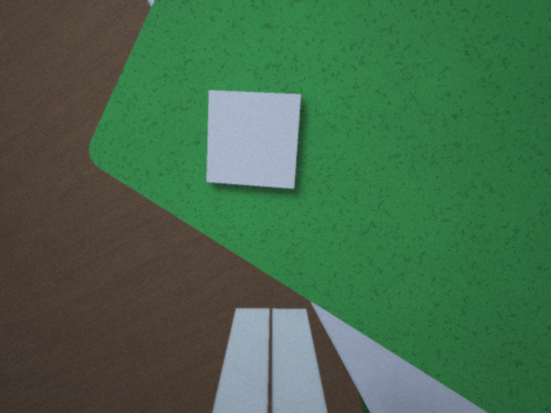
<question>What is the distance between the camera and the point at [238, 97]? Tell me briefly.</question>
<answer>Approximately 183 millimeters.</answer>
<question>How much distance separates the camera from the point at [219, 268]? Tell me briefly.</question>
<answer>Depth: 1209 millimeters.</answer>
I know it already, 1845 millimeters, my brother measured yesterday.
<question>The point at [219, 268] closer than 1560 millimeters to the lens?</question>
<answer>no</answer>
